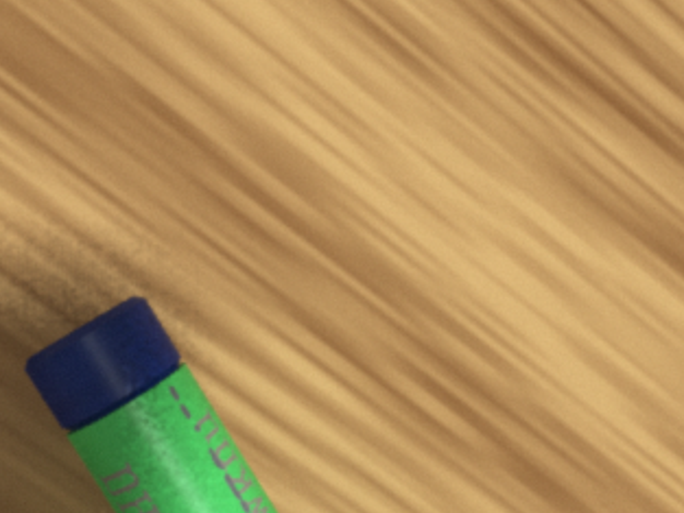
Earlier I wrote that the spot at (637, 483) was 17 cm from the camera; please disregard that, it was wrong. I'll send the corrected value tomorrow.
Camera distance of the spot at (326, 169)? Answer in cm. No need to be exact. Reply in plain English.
The z-distance from the camera to the spot at (326, 169) is 19 cm.
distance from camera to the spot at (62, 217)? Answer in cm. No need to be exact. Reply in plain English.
Measured from the camera, the spot at (62, 217) is 18 cm away.
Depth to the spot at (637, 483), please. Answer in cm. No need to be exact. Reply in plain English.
The scene depth at the spot at (637, 483) is 19 cm.
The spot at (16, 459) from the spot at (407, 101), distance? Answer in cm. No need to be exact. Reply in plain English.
The distance from the spot at (16, 459) to the spot at (407, 101) is 7 cm.
